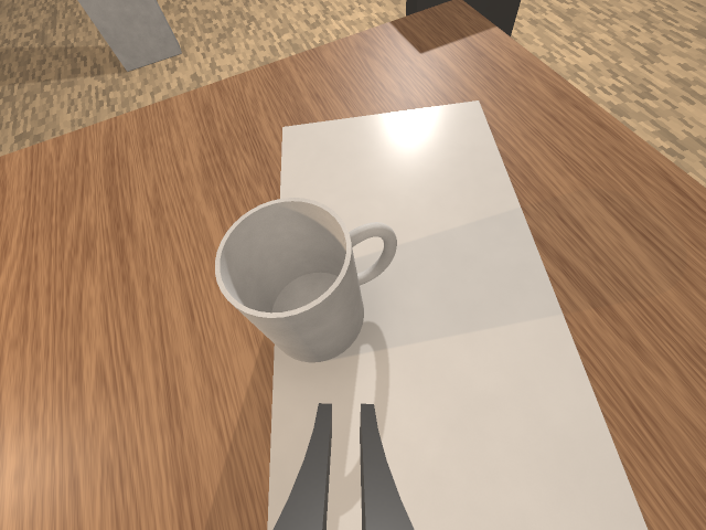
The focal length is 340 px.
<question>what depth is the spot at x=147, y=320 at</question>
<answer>313 millimetres</answer>
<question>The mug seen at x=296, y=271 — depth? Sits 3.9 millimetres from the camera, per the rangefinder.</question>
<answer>3.9 millimetres can't be right. It looks like about 303 millimetres.</answer>
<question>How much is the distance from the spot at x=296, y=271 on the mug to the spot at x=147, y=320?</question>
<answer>145 millimetres</answer>
